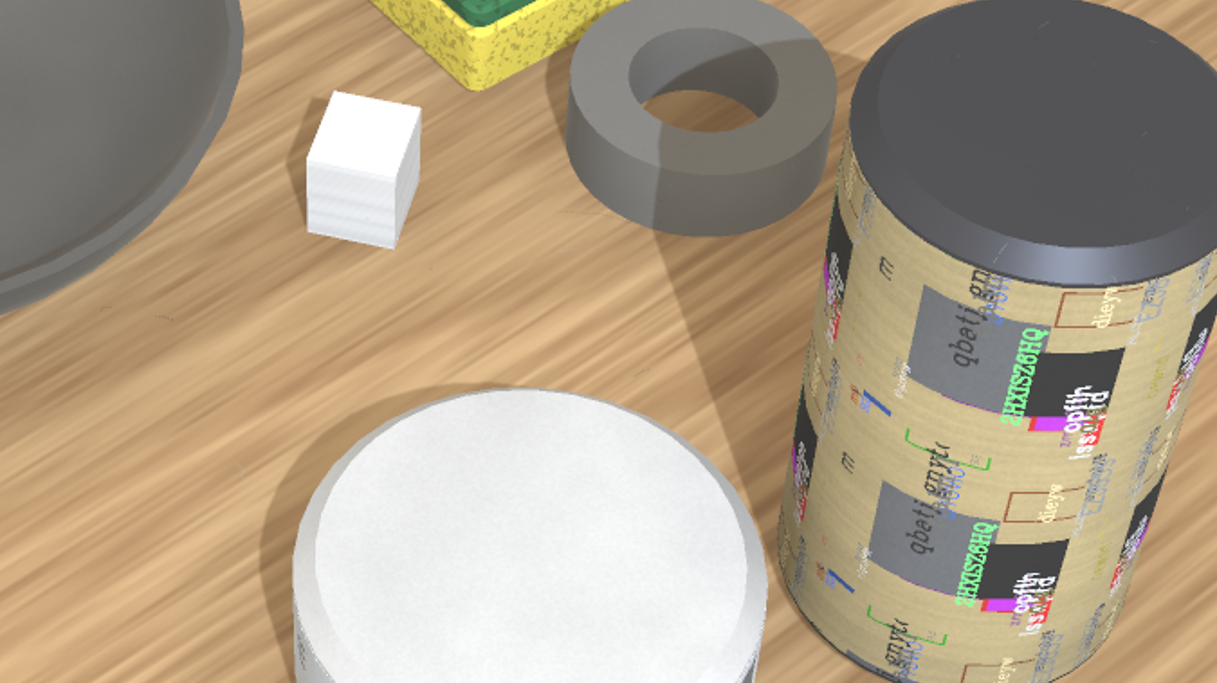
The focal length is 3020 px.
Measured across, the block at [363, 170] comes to 2.4 cm.
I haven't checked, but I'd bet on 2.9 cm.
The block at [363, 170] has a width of 2.4 cm.
